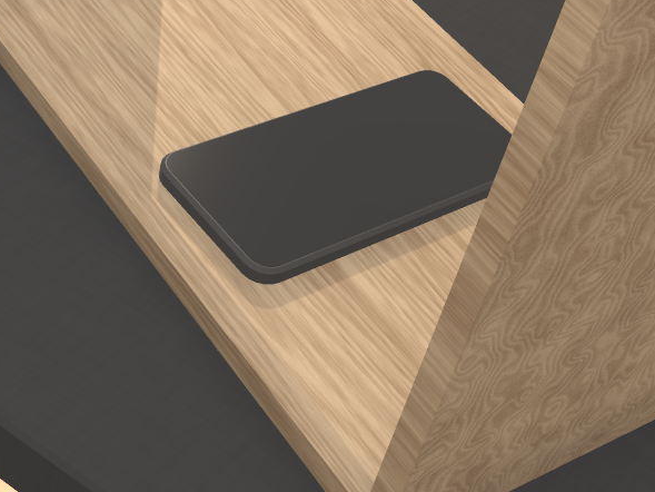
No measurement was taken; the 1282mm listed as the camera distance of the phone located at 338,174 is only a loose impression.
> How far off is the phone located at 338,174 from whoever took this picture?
That's 513mm.
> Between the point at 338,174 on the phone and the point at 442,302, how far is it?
Just about 64mm.
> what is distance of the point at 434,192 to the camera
The depth is 518mm.
